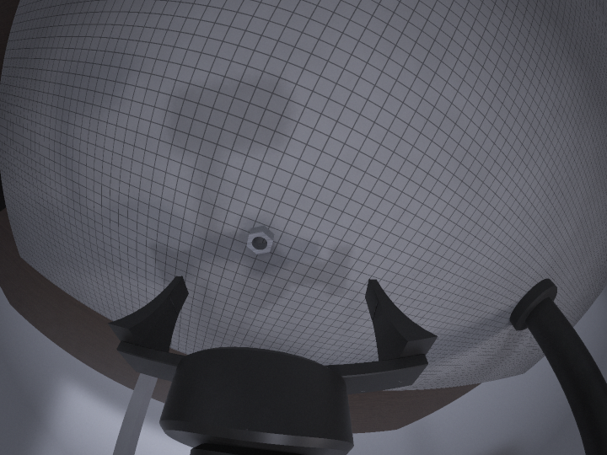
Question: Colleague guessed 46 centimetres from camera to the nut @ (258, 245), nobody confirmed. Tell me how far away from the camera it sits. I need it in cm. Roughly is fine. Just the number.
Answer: 16

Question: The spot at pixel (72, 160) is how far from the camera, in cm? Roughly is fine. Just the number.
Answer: 12

